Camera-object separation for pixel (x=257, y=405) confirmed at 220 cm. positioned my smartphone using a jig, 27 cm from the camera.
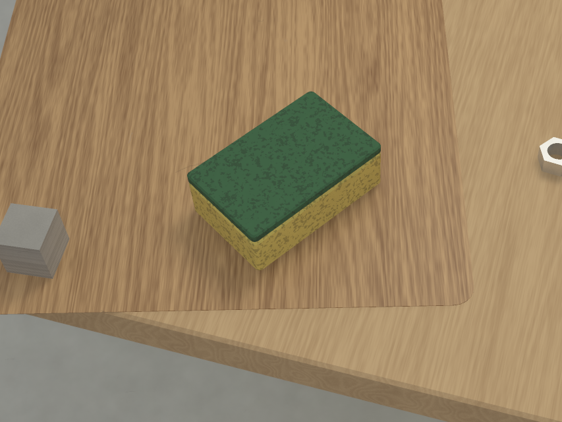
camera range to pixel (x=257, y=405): 220 cm
